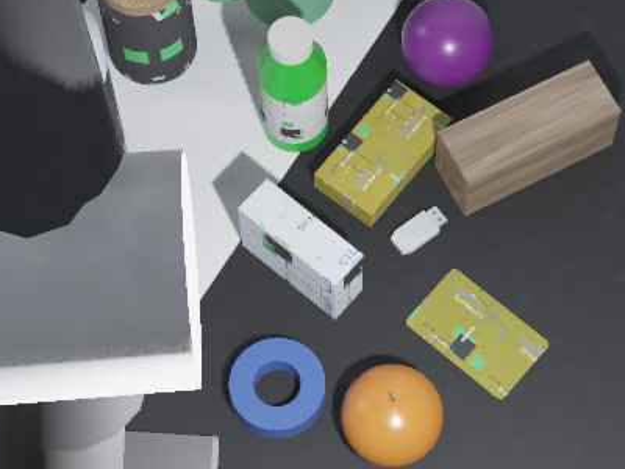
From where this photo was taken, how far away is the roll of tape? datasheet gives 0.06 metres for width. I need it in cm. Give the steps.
Physical span = 6.0 cm (from the question)
Opposite edges: (230, 388), (324, 388)
Span in the image = 324 - 230 = 94 px
Focal length ≈ 2030 px
Distance = focal length · physical span / span in the image = 2030 · 6.0 / 94 = 129.6 cm
